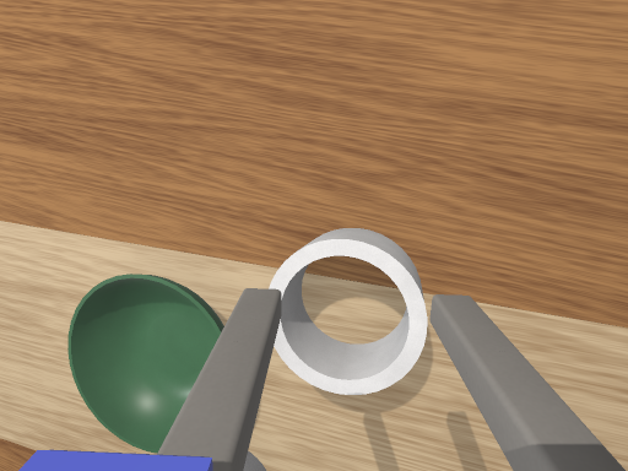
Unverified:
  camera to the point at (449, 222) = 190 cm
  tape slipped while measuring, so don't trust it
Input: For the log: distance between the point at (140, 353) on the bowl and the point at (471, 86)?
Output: 32.1 cm
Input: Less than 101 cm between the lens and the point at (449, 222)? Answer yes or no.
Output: yes
